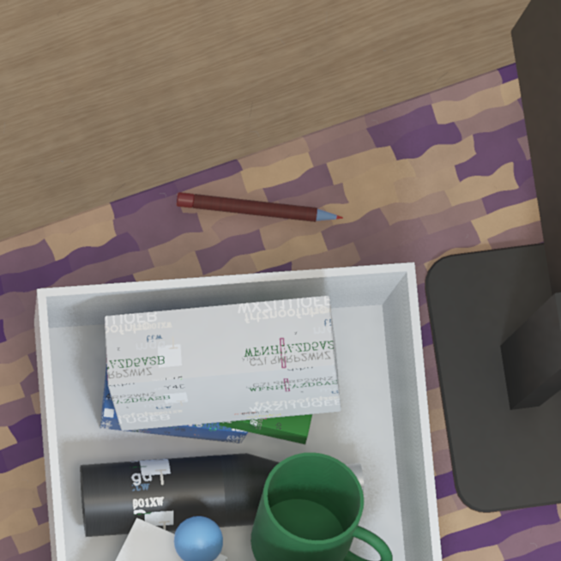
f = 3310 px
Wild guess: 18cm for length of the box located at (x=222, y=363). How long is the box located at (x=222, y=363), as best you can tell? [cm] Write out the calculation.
Depth: about 258.0 cm
Edges: (107, 374), (335, 353)
Span in pixels = sqrt((335 - 107)^2 + (374 - 353)^2) = 229 px
True span = depth * span in pixels / focal length = 258.0 * 229 / 3310 = 17.8 cm
